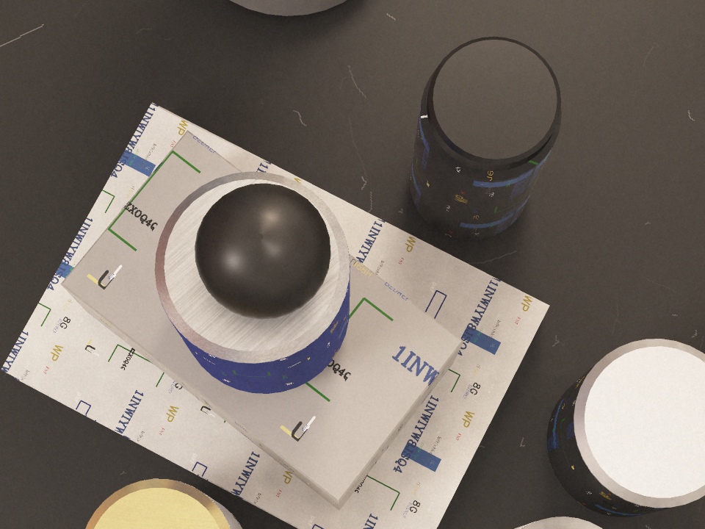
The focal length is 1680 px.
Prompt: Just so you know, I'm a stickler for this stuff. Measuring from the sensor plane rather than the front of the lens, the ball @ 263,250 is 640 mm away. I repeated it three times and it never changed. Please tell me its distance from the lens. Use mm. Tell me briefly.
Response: 640 mm from the camera.

